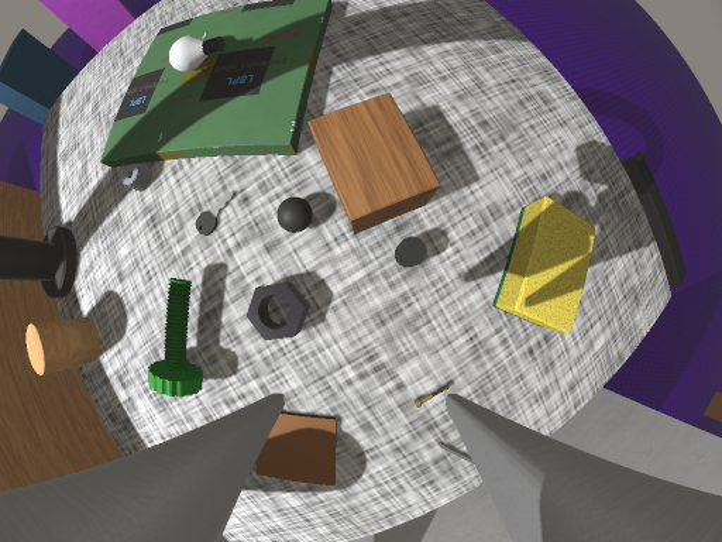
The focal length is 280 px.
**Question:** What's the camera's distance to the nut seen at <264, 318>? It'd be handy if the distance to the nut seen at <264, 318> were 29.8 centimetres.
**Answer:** 19.9 centimetres

